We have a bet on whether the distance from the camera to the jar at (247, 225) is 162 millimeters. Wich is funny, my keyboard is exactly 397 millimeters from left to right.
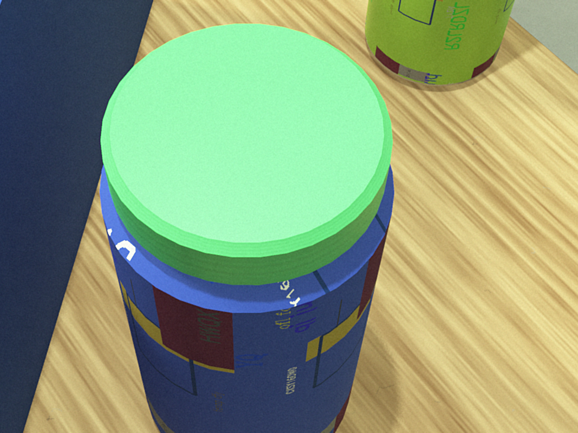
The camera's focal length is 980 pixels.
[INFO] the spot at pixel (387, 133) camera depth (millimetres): 197
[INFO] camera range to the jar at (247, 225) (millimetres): 183
